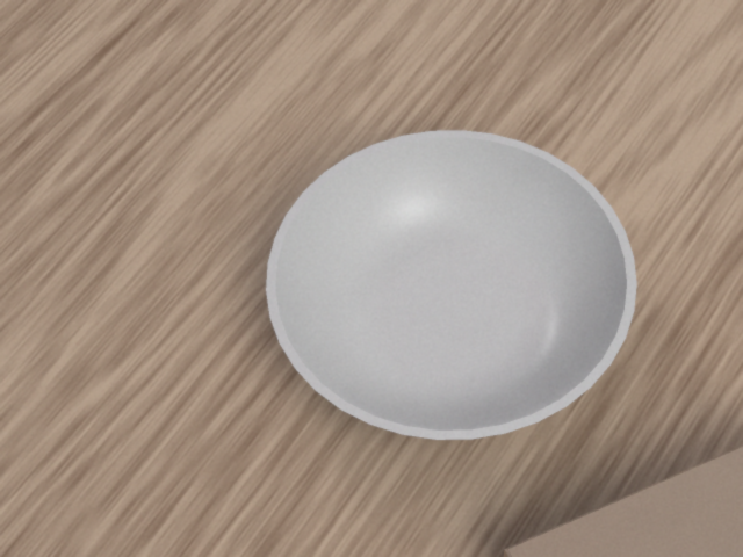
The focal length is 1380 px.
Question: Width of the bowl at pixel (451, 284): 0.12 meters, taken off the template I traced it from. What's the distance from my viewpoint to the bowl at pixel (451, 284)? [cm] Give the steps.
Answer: Real size ≈ 12.0 cm (as stated)
Edge pixels: (266, 284), (636, 284)
Apparent size = 636 - 266 = 370 px
Distance from the camera = focal length × real size / apparent size = 1380 × 12.0 / 370 = 44.8 cm
